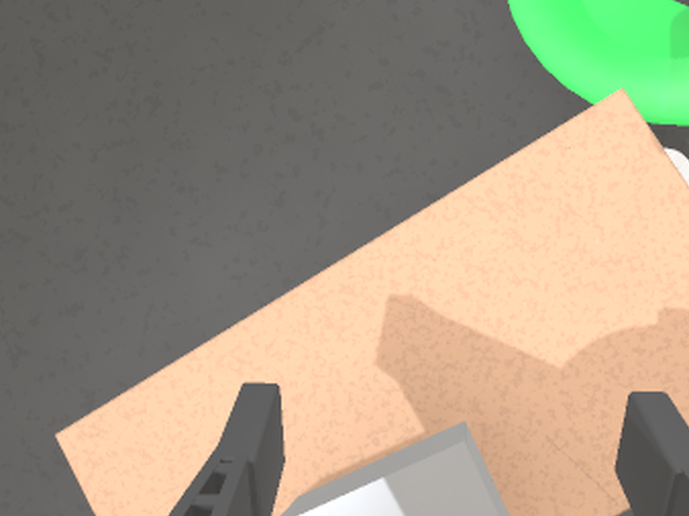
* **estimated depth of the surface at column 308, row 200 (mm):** 288
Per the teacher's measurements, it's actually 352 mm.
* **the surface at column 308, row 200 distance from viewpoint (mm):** 352
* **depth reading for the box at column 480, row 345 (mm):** 234
